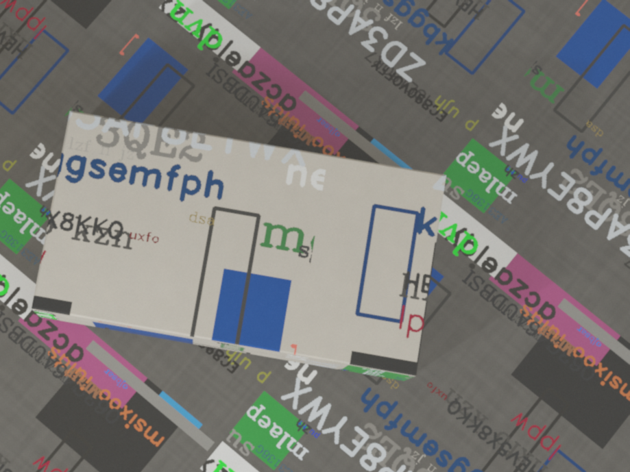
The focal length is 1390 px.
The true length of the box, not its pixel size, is 17 cm.
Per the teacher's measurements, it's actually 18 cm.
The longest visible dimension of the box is 18 cm.
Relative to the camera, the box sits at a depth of 65 cm.
